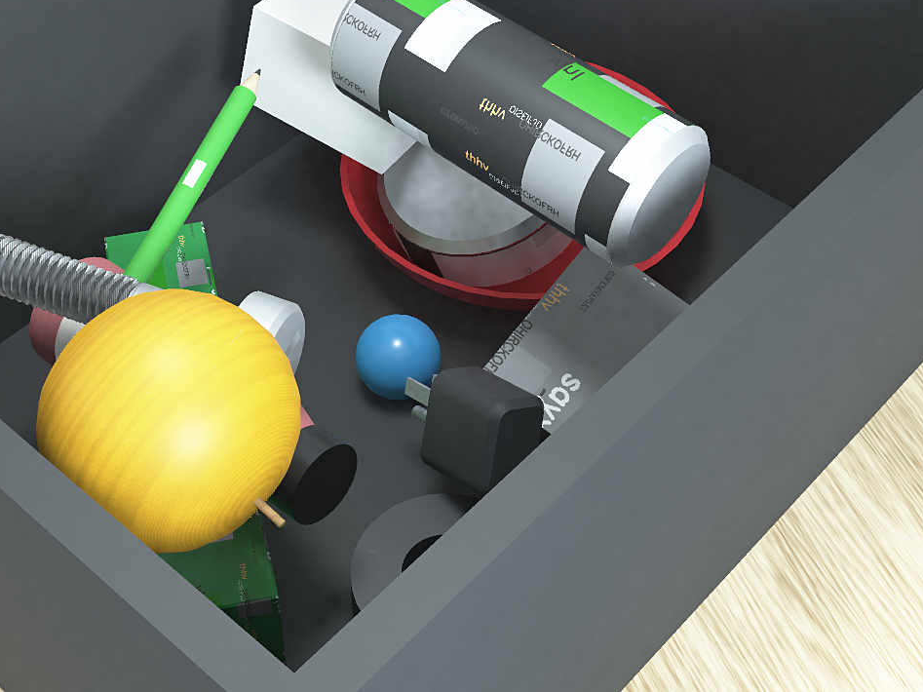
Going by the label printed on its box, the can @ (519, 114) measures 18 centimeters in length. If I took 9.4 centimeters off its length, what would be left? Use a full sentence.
It works out to 8.6 centimeters.
